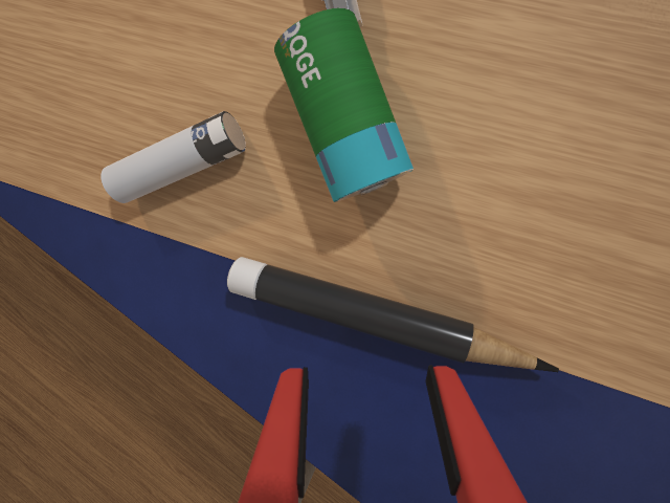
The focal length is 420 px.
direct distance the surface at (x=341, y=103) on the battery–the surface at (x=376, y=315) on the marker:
83 millimetres.
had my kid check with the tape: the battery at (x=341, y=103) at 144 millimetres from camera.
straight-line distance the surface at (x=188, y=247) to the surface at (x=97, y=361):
1055 millimetres.
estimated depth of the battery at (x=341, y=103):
144 millimetres.
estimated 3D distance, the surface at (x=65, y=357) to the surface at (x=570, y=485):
1228 millimetres.
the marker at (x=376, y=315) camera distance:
170 millimetres.
